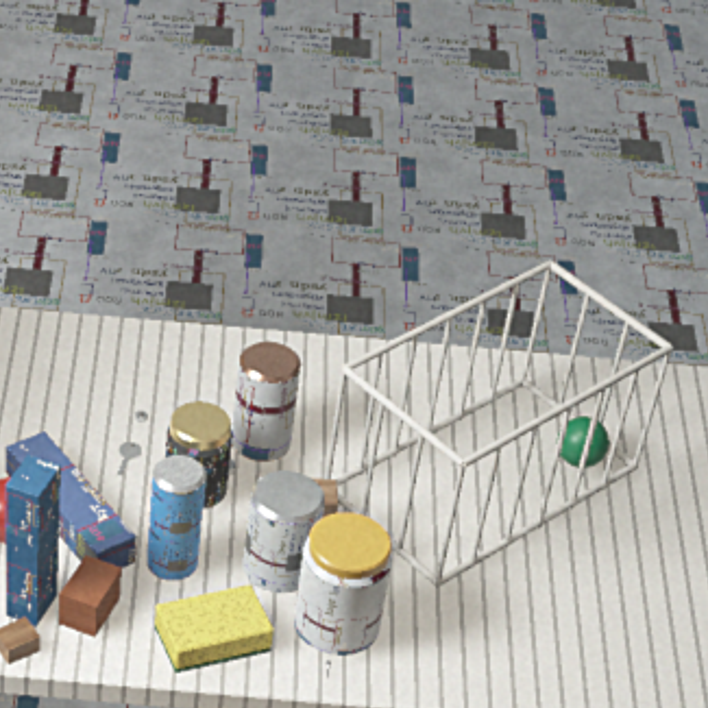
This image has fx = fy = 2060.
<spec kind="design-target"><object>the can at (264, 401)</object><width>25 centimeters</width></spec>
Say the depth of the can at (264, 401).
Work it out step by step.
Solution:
Physical span ≈ 6.2 cm
Opposite edges: (237, 398), (295, 405)
Apparent span = √((295 - 237)² + (405 - 398)²) = 58 px
Distance from the camera = focal length × physical span / apparent span = 2060 × 6.2 / 58 = 220.2 cm
